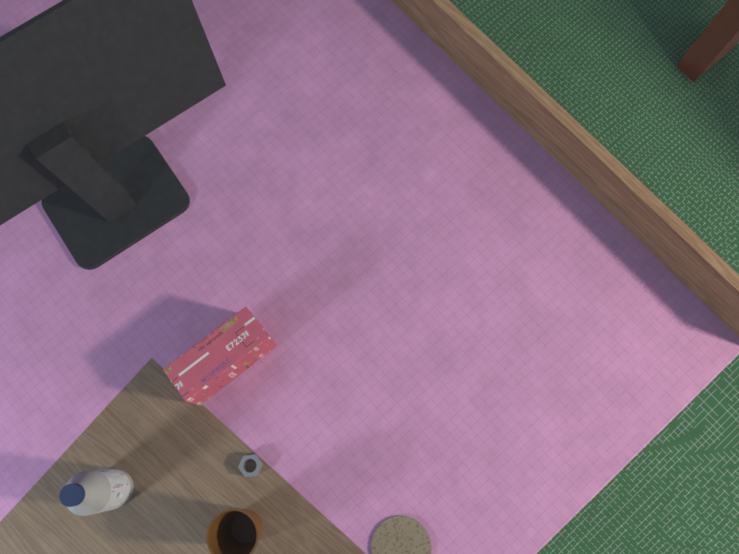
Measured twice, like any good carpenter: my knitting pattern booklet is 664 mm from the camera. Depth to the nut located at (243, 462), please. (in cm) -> 108.3 cm
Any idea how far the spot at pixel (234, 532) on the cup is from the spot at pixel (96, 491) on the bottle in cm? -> 22.3 cm
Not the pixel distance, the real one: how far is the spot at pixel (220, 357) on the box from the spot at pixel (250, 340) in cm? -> 5.2 cm
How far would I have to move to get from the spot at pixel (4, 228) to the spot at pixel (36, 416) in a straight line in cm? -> 33.3 cm
